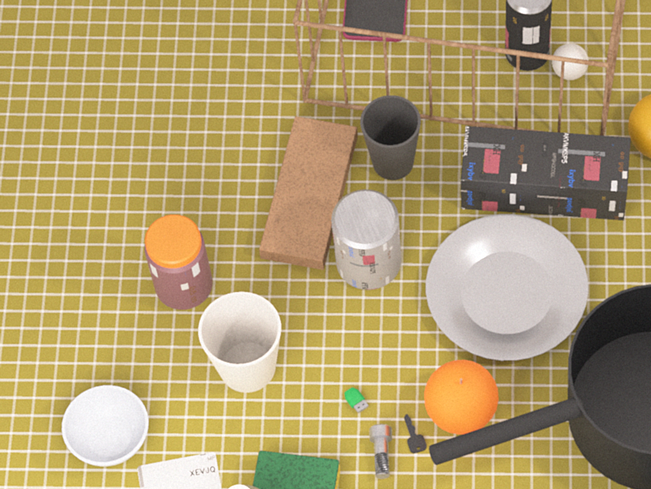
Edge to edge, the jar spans 0.06 m.
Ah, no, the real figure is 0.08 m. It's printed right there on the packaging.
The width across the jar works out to 0.08 m.
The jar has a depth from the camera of 3.31 m.
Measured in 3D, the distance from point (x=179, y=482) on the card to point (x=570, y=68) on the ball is 0.83 m.
